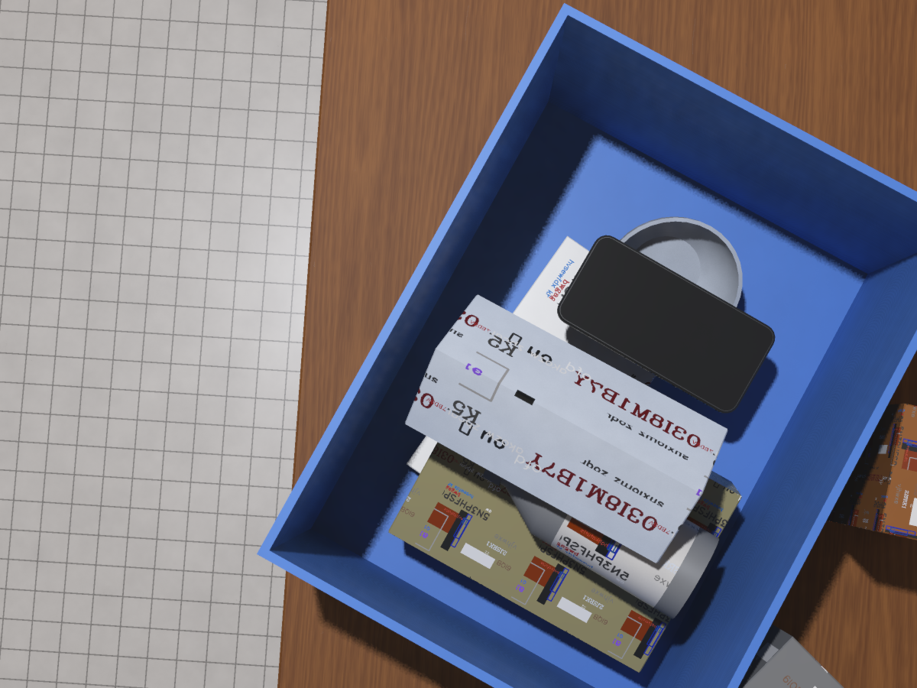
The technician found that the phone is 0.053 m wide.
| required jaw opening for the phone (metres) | 0.053 |
